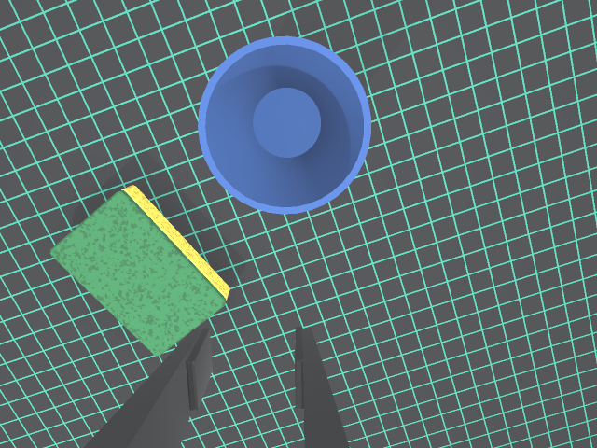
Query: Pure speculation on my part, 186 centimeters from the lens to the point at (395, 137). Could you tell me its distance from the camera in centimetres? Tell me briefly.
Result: Estimated at 26.9 centimeters.
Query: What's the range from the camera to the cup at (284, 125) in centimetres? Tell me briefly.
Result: It's about 26.2 centimeters away.
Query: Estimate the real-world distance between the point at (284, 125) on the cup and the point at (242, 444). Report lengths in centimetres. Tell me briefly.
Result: I'd say 25.3 centimeters.
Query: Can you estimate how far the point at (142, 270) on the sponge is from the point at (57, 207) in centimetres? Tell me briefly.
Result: About 7.6 centimeters, straight-line.
